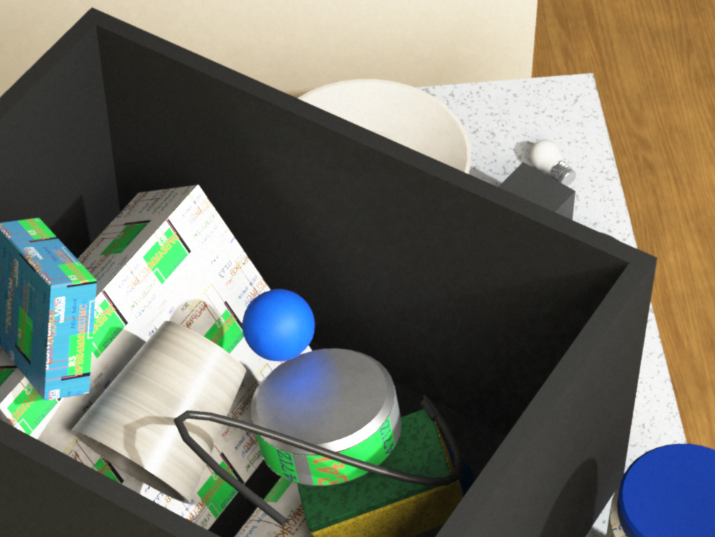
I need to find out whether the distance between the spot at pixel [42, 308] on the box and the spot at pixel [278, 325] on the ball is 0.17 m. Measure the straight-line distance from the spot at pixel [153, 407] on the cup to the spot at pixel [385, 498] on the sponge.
roughly 0.14 m

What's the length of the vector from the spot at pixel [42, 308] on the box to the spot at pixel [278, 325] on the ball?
roughly 0.14 m

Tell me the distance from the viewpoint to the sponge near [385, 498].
roughly 1.25 m

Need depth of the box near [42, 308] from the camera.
roughly 1.22 m

